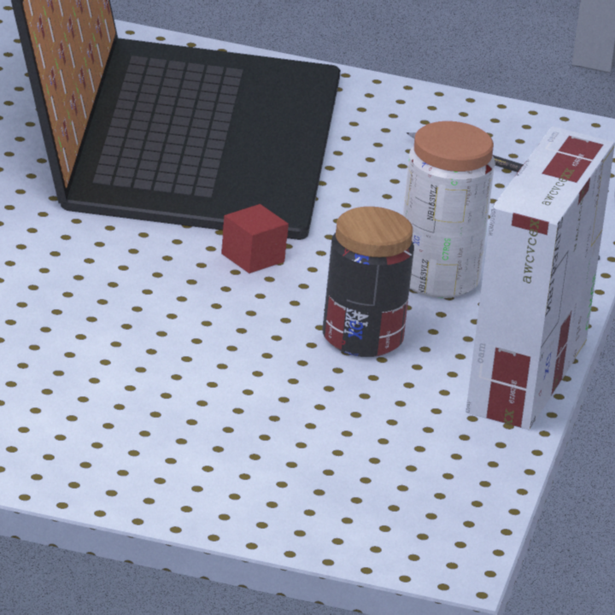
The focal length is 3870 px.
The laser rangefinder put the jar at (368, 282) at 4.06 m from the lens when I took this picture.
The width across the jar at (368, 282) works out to 0.09 m.
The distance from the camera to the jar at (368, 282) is 4.06 m.
